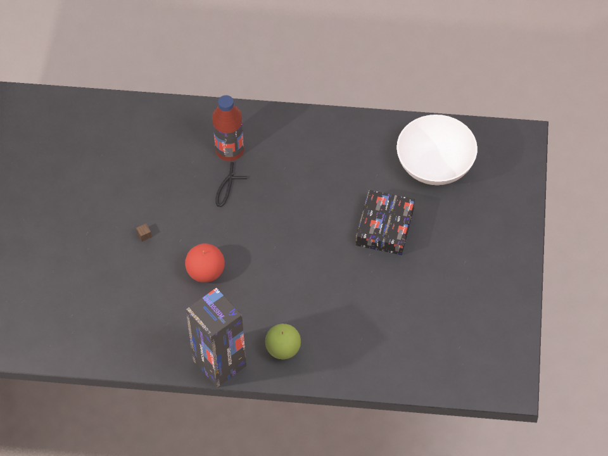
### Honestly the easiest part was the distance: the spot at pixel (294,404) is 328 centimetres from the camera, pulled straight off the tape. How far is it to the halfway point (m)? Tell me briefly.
That would be 1.64 meters.

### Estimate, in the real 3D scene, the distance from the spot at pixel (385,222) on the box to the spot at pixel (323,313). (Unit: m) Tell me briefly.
Straight line: 0.17 meters.

